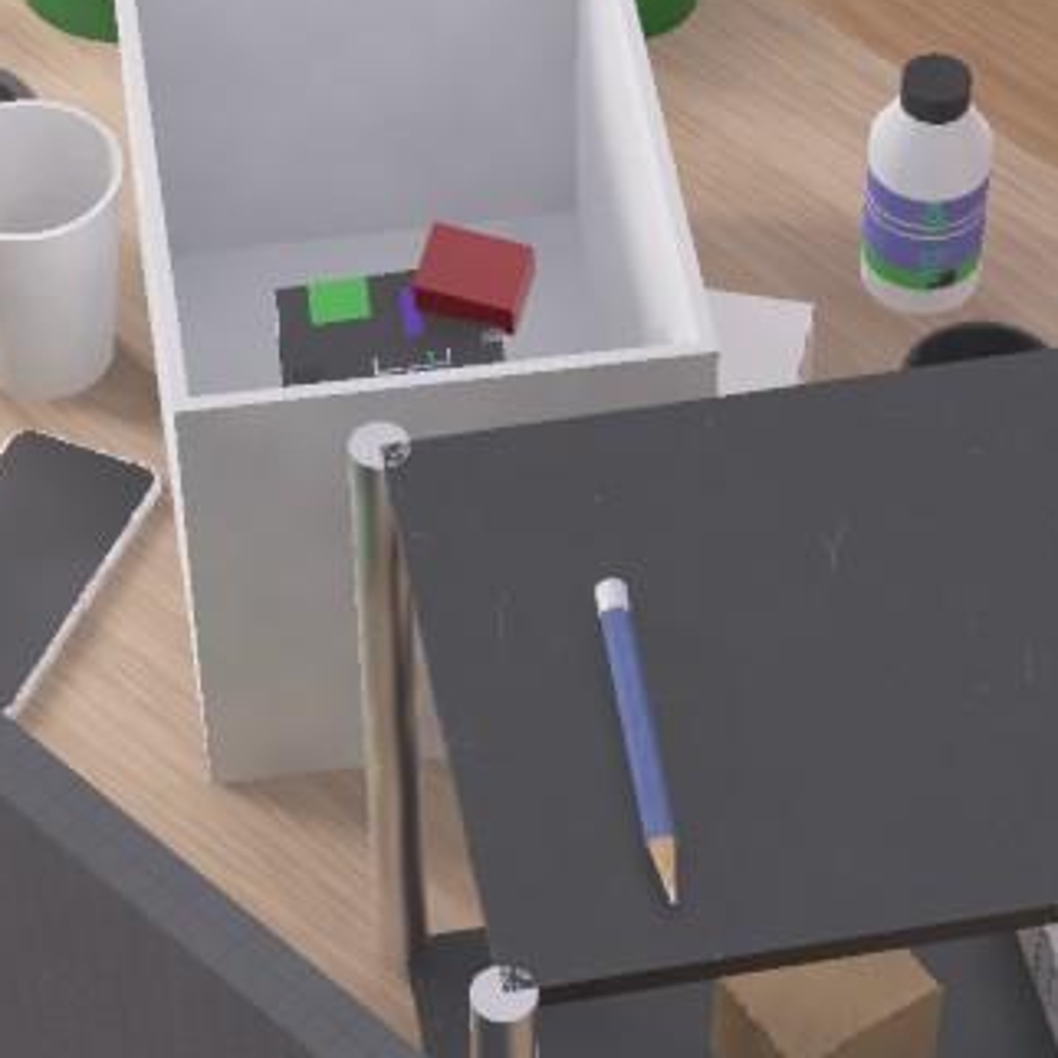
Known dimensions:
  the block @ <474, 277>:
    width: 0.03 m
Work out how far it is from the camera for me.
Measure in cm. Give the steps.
Real span ≈ 3.0 cm (given)
Edge pixels: (422, 265), (527, 292)
Span in pixels = √((527 − 422)² + (292 − 265)²) = 108 px
Focal length ≈ 4390 px
Distance from the camera = focal length × real span / span in pixels = 4390 × 3.0 / 108 = 121.9 cm
